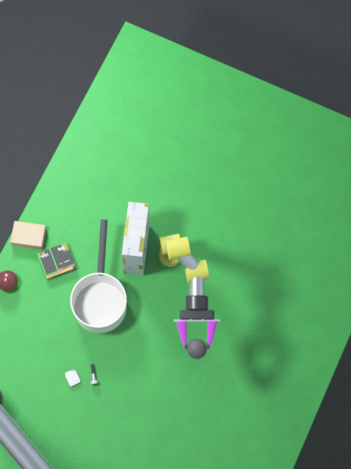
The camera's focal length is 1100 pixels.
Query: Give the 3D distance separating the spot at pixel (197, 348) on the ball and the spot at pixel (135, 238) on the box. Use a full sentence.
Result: Between the spot at pixel (197, 348) on the ball and the spot at pixel (135, 238) on the box, the distance is 0.41 metres.
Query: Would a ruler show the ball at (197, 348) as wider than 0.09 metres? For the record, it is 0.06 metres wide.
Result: no
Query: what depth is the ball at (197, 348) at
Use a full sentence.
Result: The z-distance from the camera to the ball at (197, 348) is 3.34 metres.
